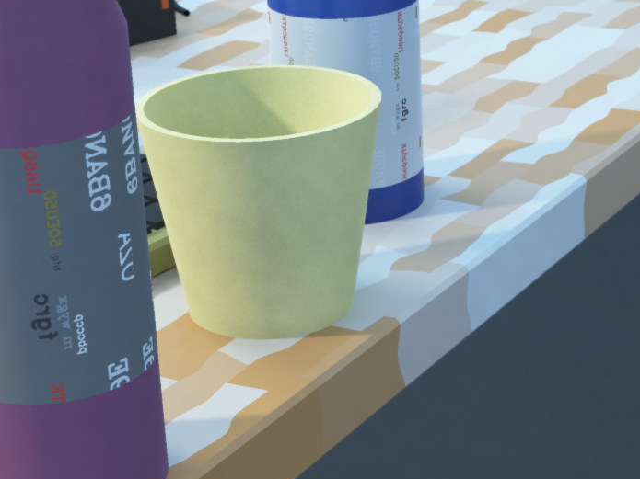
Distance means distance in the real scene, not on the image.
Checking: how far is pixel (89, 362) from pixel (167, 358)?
11.6 cm
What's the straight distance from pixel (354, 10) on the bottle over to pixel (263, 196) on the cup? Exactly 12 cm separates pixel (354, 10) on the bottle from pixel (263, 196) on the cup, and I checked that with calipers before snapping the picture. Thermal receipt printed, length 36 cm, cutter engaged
12 cm
